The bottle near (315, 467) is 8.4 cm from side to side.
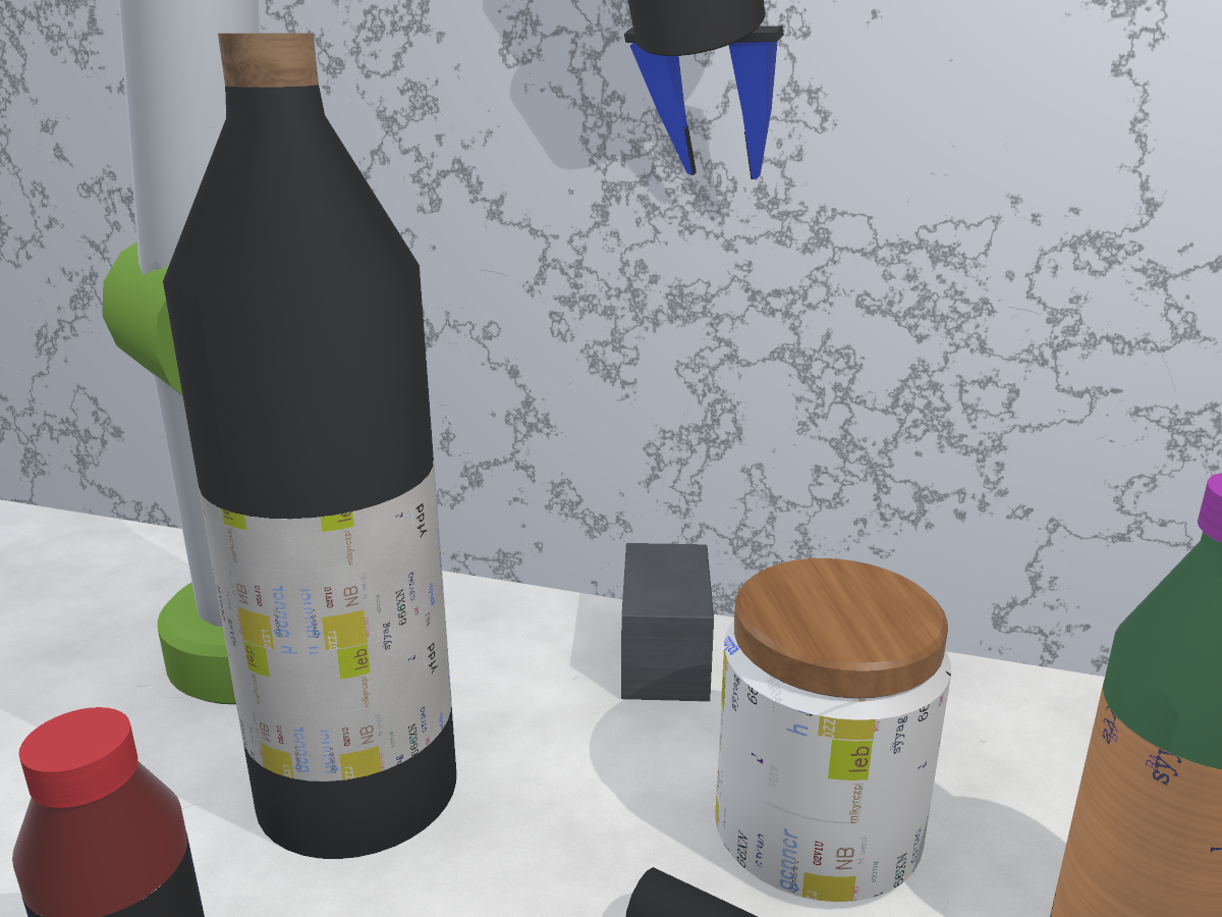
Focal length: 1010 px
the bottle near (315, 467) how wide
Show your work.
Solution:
Physical span = 8.4 cm (your figure)
Answer: 8.4 cm
